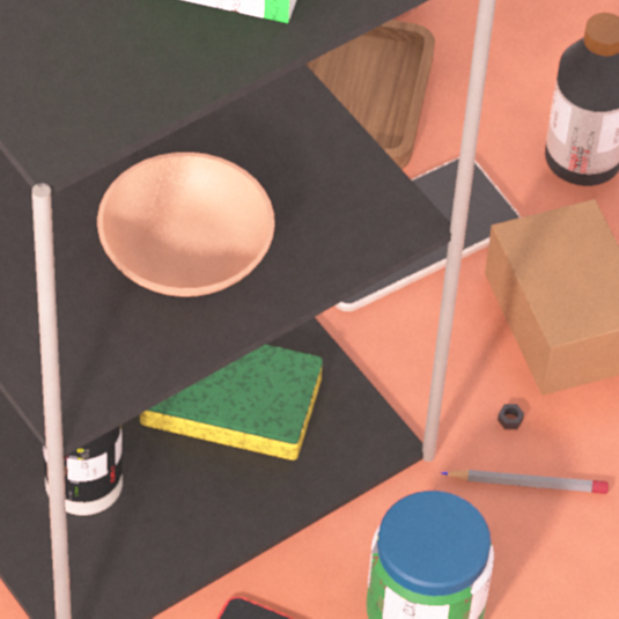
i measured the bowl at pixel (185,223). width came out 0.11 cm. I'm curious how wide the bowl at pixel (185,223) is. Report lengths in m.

That 0.11 cm doesn't fit this picture. I'd estimate 0.11 meters.

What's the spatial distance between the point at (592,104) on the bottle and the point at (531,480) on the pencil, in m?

0.28 meters

